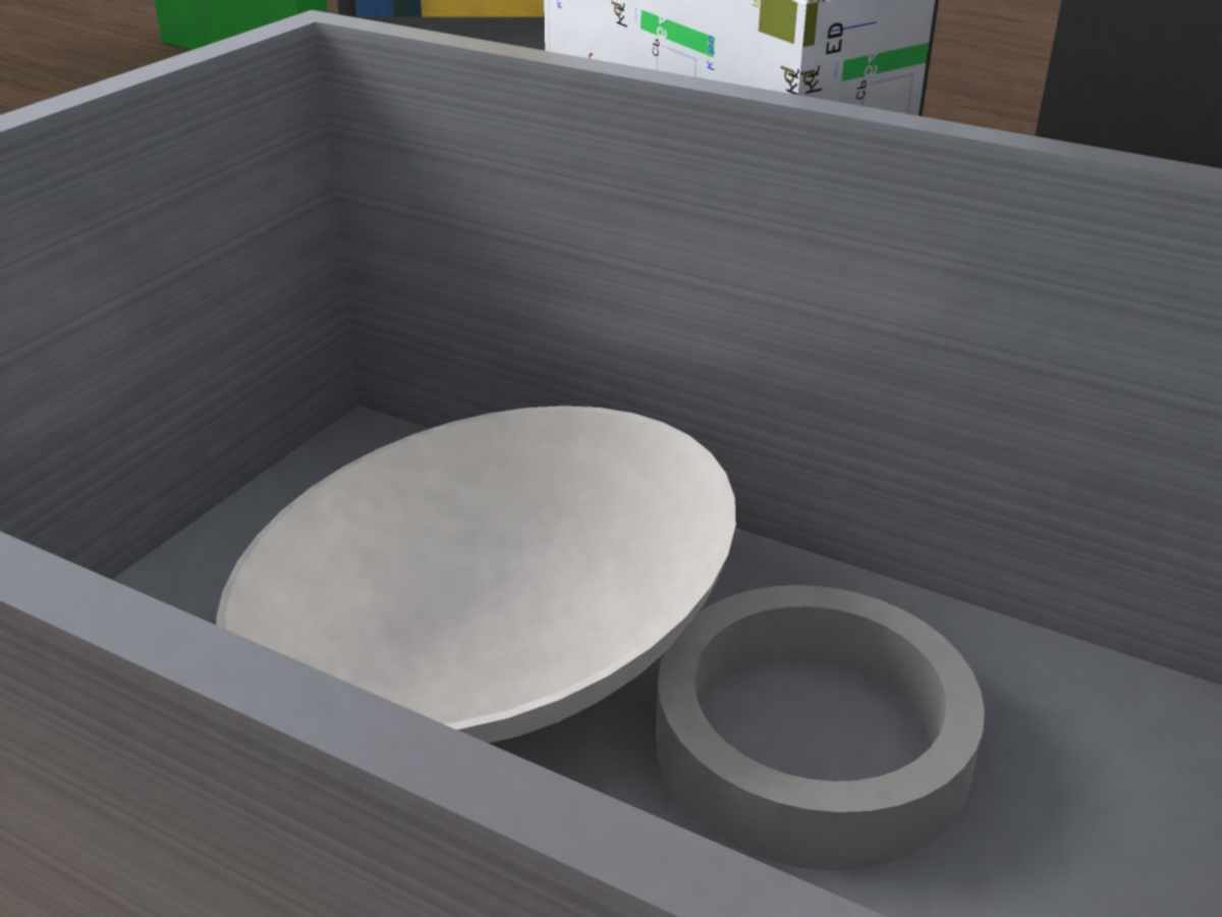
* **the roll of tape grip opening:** 9.4 cm
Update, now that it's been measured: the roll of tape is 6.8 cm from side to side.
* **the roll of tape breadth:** 6.8 cm
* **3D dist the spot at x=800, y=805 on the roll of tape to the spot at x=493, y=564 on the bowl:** 11.3 cm
